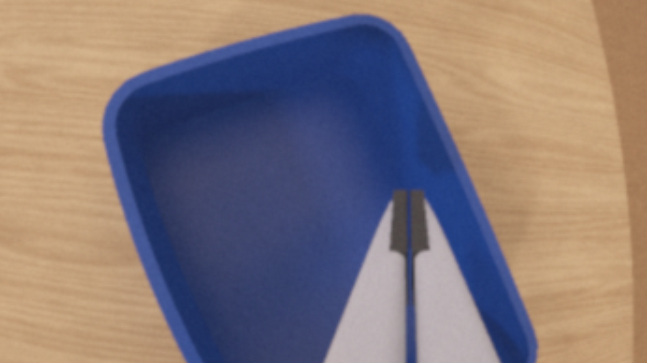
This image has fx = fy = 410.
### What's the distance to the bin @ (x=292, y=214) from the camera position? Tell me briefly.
The distance from the camera to the bin @ (x=292, y=214) is 192 mm.

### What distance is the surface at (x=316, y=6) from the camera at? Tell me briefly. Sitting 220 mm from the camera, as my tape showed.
The range from the camera to the surface at (x=316, y=6) is 220 mm.

